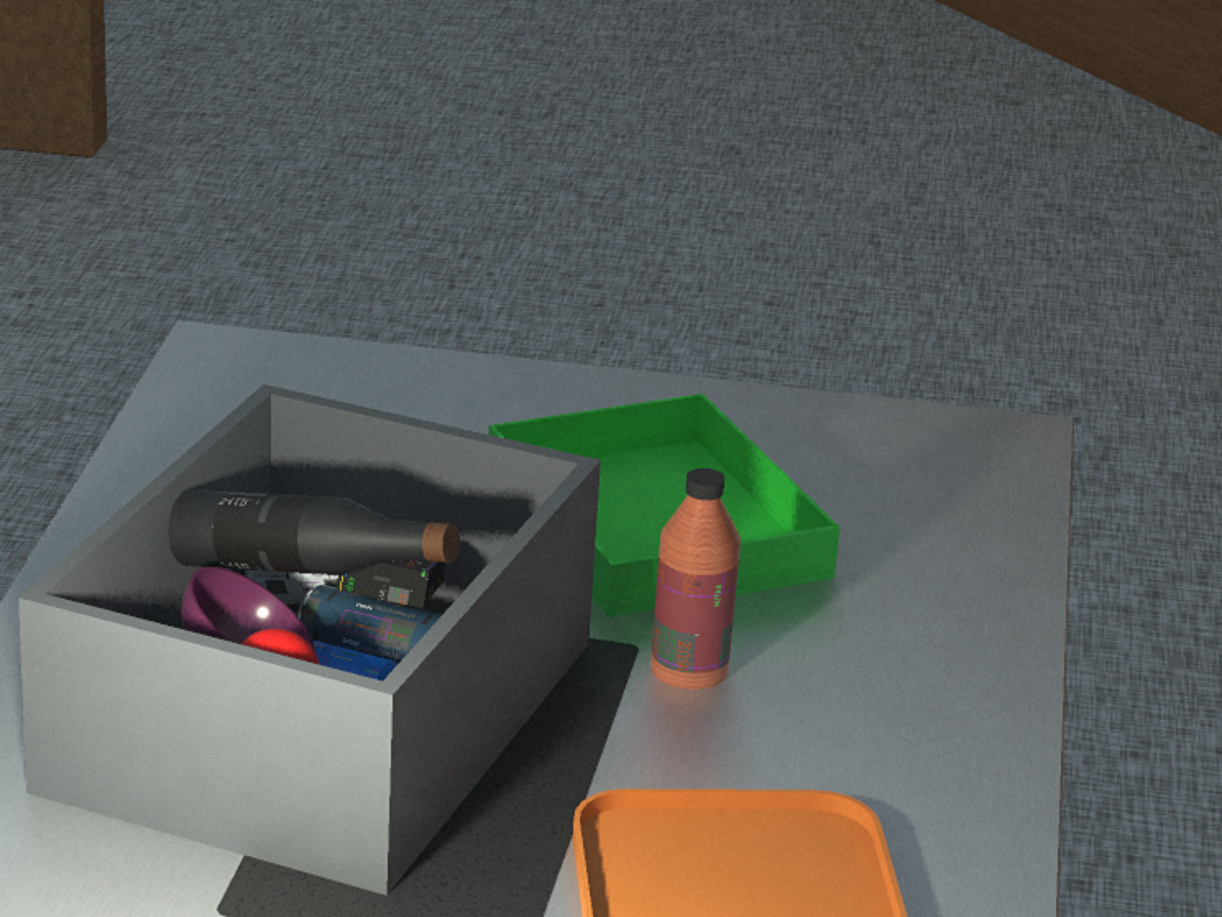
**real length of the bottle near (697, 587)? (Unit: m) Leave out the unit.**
0.18

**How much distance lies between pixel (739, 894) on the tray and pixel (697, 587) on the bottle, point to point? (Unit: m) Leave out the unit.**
0.31

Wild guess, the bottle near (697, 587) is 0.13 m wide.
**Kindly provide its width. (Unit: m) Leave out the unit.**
0.06

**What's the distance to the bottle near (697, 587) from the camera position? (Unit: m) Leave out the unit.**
2.48

